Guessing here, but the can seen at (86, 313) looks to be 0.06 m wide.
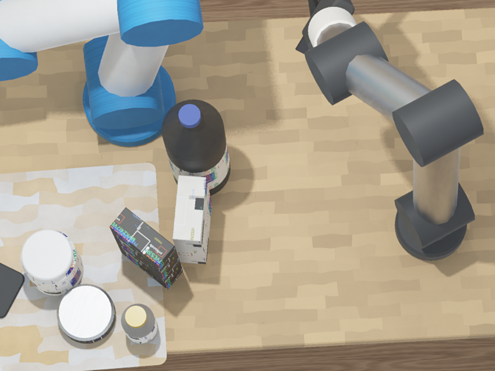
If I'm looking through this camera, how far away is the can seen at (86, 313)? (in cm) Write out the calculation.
True size ≈ 8.3 cm
Opposite edges: (62, 329), (110, 297)
Apparent size = sqrt((110 - 62)^2 + (329 - 297)^2) = 58 px
Focal length ≈ 1970 px
Distance from the camera = focal length * true size / apparent size = 1970 * 8.3 / 58 = 281.9 cm
